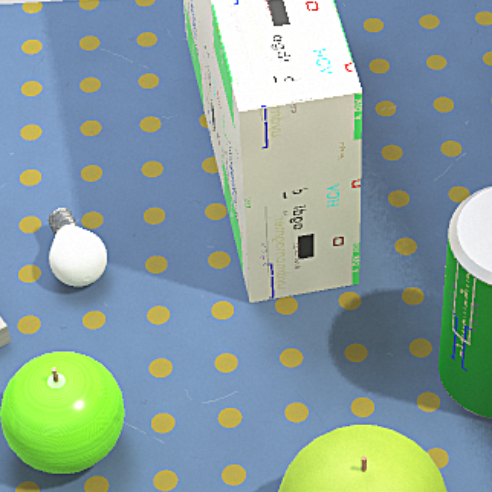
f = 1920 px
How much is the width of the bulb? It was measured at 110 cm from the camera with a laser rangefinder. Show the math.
Depth ≈ 110.0 cm, as given
Edge pixels: (53, 234), (98, 277)
Size in the image = √((98 − 53)² + (277 − 234)²) = 62 px
Actual size = depth × size in the image / focal length = 110.0 × 62 / 1920 = 3.6 cm
